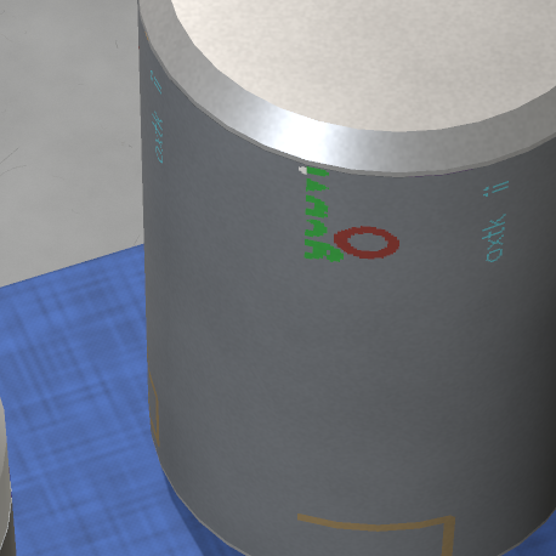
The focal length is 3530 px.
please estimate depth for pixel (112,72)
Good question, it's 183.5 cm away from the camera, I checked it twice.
183.5 cm
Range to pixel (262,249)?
51.1 cm
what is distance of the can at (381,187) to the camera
49.3 cm
